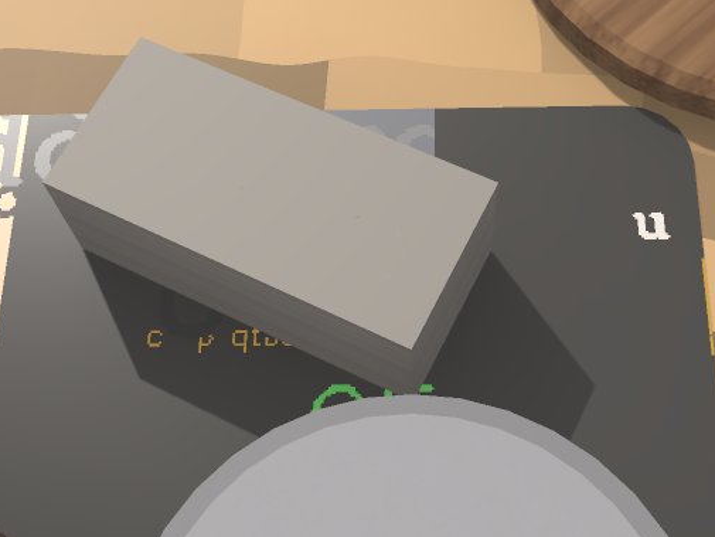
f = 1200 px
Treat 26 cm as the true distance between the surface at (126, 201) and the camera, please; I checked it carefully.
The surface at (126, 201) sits 26 cm from the camera.
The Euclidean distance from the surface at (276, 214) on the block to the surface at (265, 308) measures 2.2 cm.
